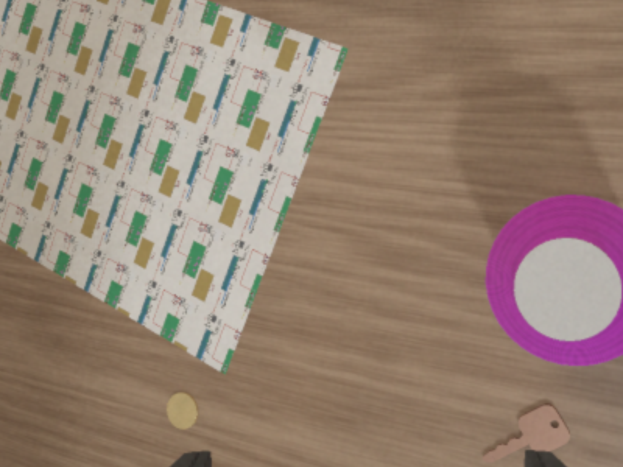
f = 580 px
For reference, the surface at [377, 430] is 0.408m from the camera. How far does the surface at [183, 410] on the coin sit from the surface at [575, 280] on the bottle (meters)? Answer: 0.362m
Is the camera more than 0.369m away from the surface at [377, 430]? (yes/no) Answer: yes
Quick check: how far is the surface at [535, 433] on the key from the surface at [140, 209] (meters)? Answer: 0.351m
